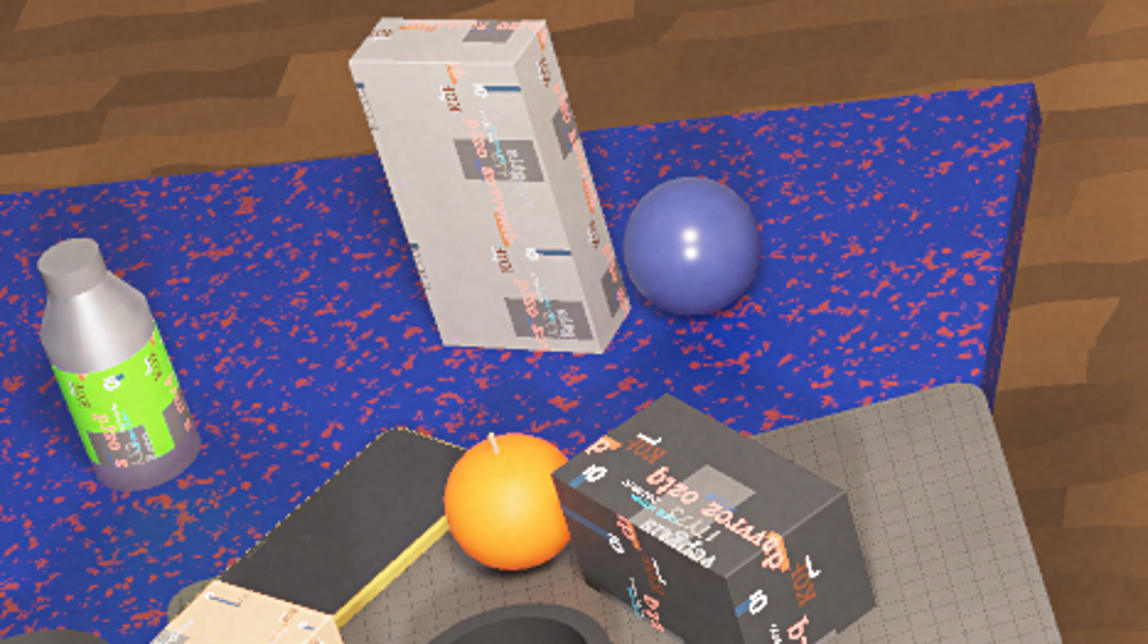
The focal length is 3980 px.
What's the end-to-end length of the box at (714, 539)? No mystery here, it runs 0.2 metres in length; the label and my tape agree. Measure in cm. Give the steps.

Real size ≈ 20.0 cm (your figure)
There's nothing to calculate: the length is 20.0 cm.
